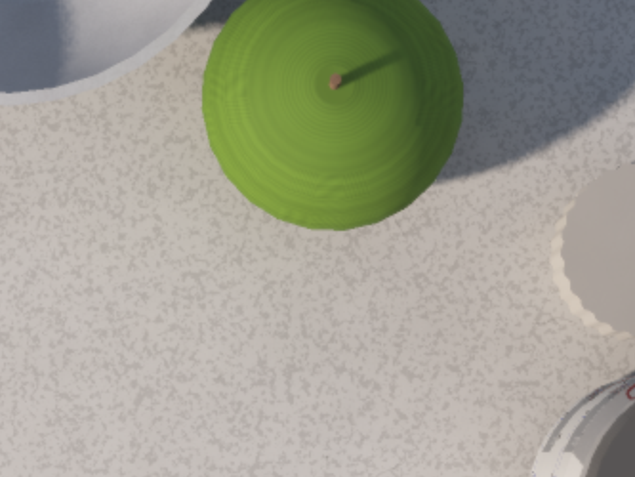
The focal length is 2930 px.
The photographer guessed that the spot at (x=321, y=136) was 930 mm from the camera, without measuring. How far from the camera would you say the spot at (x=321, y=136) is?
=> 674 mm
